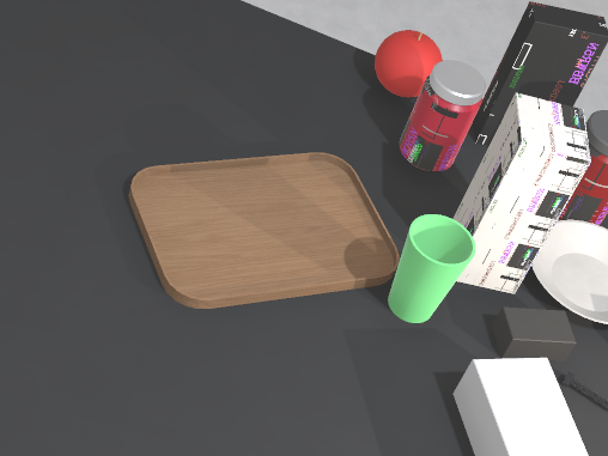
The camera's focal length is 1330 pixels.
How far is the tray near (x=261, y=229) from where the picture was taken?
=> Around 51.9 inches.
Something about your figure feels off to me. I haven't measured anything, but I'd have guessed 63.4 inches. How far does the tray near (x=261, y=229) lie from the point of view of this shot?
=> It's roughly 51.9 inches from the lens.
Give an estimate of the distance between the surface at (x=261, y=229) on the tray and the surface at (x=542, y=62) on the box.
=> Roughly 14.3 inches.
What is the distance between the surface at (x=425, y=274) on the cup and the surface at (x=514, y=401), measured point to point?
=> Just about 5.6 inches.
